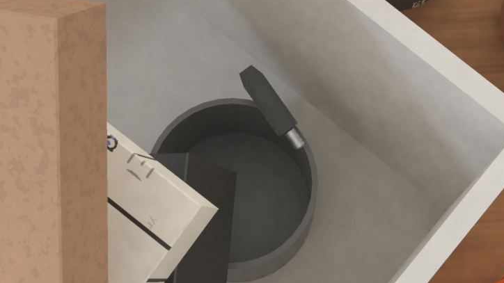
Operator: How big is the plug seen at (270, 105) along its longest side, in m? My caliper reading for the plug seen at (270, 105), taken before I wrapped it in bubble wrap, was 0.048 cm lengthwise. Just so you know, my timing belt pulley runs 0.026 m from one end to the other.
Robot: That 0.048 cm doesn't fit this picture. I'd estimate 0.048 m.
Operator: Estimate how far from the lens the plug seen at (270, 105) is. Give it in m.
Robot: The plug seen at (270, 105) sits about 0.633 m away.
